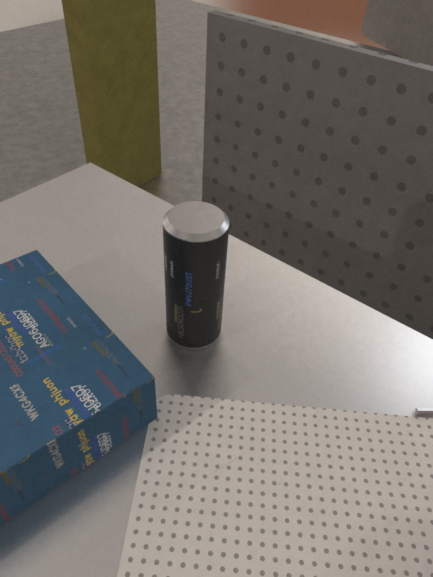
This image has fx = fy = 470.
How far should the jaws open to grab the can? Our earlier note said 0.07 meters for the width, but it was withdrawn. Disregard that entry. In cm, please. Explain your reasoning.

Depth ≈ 39.5 cm
Endpoints: (164, 274), (225, 274)
Apparent size = 225 − 164 = 61 px
True size = depth × apparent size / focal length = 39.5 × 61 / 470 = 5.1 cm
